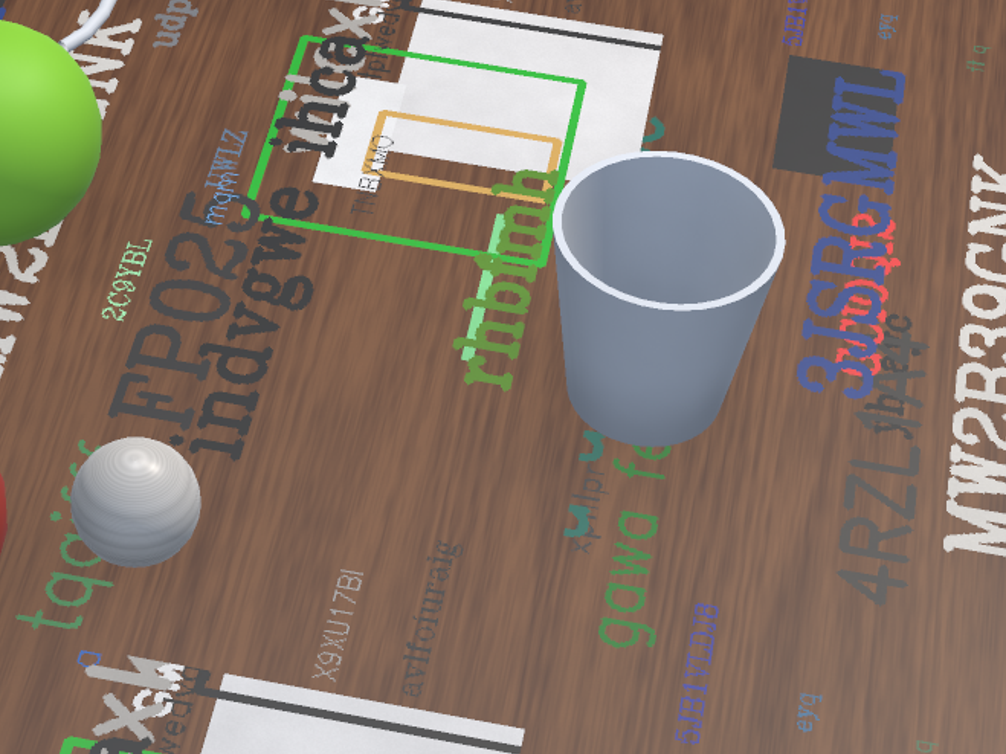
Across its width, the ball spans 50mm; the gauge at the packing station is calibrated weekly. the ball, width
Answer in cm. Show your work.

Physical size ≈ 5.0 cm (as stated)
No estimate is needed, so the answer is 5.0 cm.
